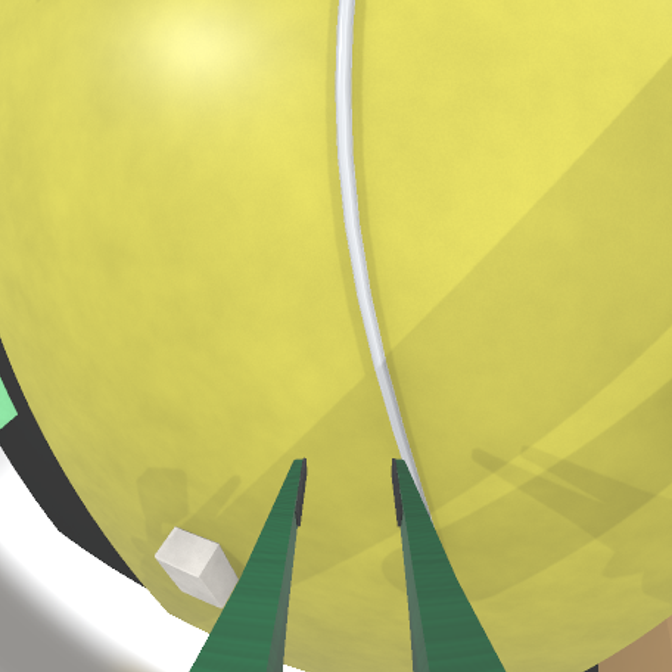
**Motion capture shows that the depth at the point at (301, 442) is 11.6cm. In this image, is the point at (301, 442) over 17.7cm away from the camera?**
no

